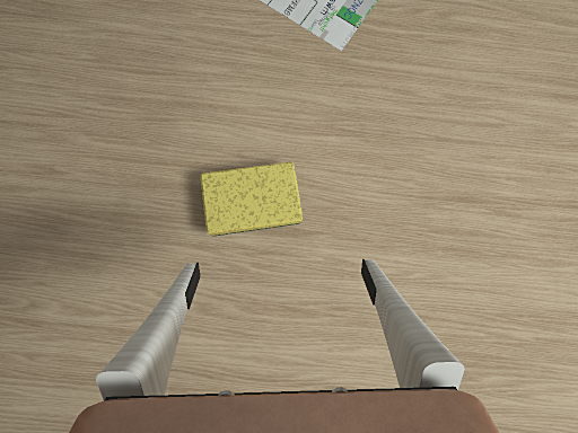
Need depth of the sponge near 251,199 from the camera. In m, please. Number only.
0.321
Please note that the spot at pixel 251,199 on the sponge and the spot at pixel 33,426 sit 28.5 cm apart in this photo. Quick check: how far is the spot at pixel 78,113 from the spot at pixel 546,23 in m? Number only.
0.544
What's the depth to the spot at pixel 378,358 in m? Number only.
0.325
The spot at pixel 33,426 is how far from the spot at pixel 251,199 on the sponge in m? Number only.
0.285
